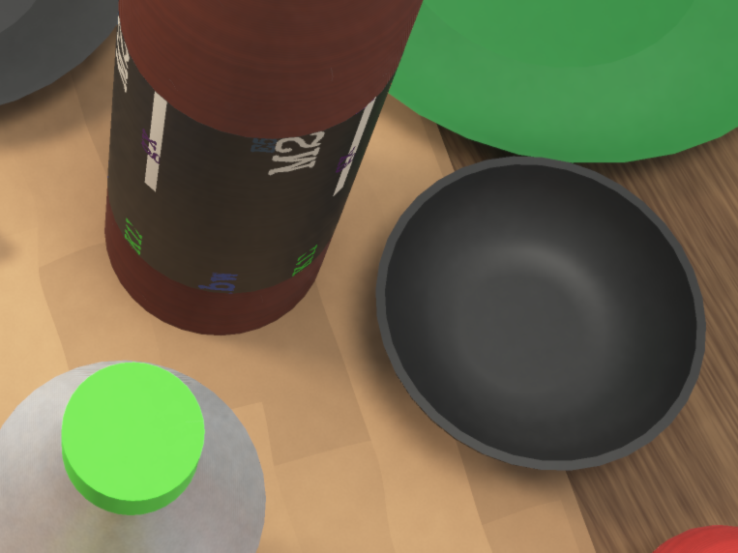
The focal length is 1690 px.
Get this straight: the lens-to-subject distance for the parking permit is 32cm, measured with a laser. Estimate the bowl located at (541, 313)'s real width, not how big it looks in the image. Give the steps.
Distance ~ 54.2 cm
Opposite edges: (377, 313), (704, 313)
Apparent size = 704 - 377 = 327 px
True size = distance * apparent size / focal length = 54.2 * 327 / 1690 = 10.5 cm
